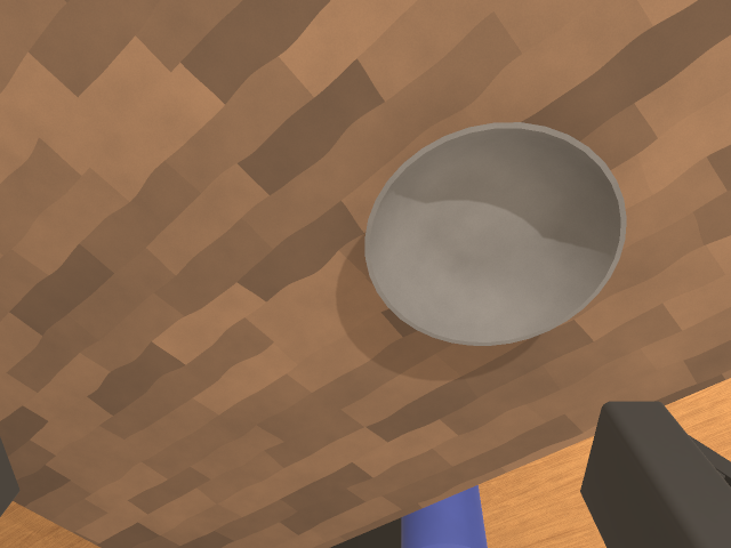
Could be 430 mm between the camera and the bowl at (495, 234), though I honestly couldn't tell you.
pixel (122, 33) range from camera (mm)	278
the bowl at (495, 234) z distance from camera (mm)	329
